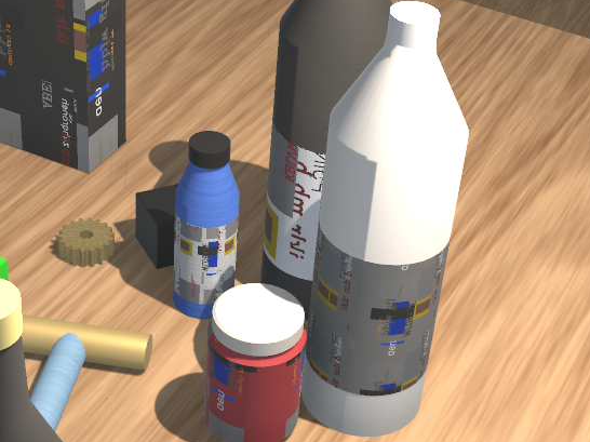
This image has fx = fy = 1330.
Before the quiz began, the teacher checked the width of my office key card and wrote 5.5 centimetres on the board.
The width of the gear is 4.3 centimetres.
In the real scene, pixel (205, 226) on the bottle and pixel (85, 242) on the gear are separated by 13.8 centimetres, point to point.
